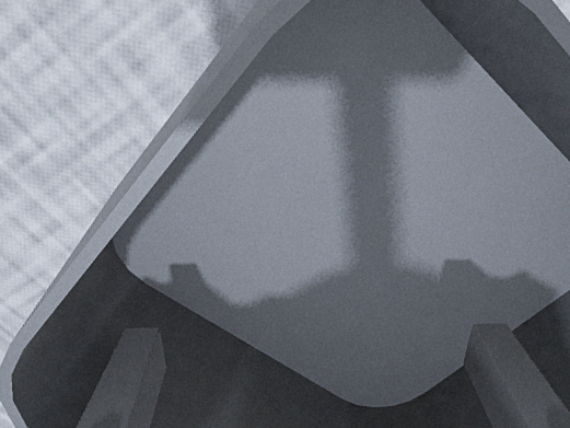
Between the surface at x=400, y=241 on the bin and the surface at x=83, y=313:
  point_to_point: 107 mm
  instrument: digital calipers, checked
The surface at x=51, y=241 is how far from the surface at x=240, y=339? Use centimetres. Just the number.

8

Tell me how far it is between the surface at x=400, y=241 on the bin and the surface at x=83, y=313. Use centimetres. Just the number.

10.7

